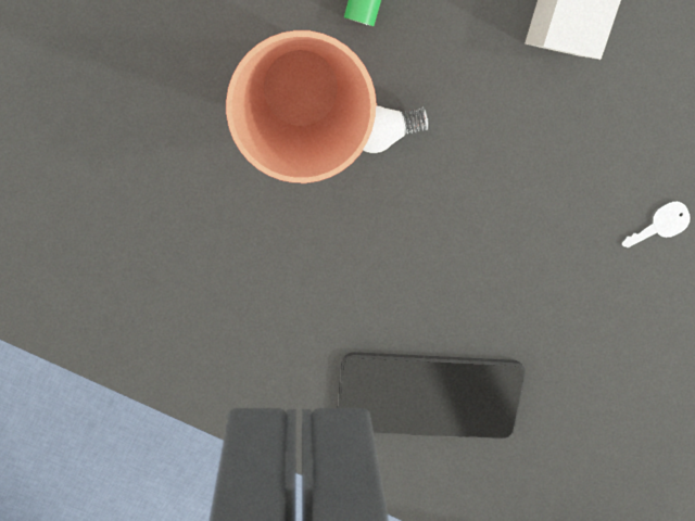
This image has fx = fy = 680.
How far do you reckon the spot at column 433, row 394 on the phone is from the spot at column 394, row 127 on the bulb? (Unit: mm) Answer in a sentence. I'd say 229 mm.
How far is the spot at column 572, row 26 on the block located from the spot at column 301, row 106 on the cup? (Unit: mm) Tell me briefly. About 186 mm, straight-line.
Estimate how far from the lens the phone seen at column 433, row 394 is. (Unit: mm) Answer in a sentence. I'd say 570 mm.
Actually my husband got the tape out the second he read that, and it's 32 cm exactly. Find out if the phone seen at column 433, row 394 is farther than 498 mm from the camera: no
